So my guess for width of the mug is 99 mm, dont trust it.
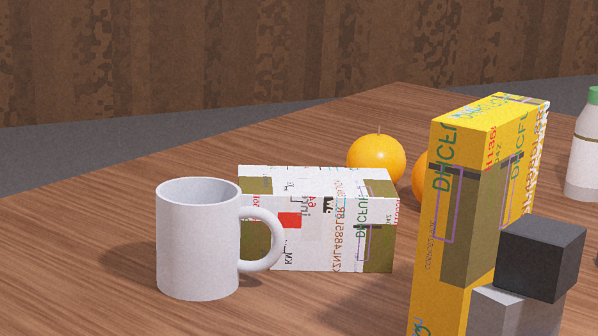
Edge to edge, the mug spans 101 mm.
